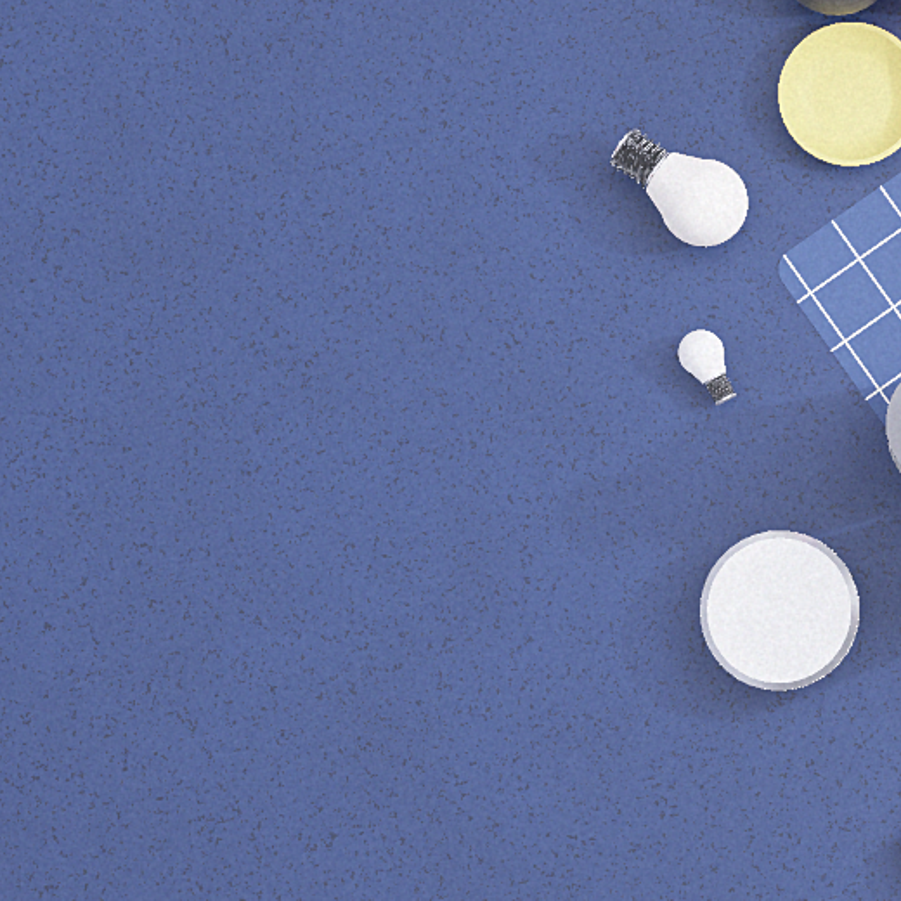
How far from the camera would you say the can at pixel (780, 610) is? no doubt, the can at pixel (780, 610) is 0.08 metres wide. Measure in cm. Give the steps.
Physical span ≈ 8.0 cm (from the question)
Edge pixels: (723, 666), (835, 555)
Span in pixels = sqrt((835 - 723)^2 + (666 - 555)^2) = 158 px
Focal length ≈ 3450 px
Distance from the camera = focal length * physical span / span in pixels = 3450 * 8.0 / 158 = 174.7 cm
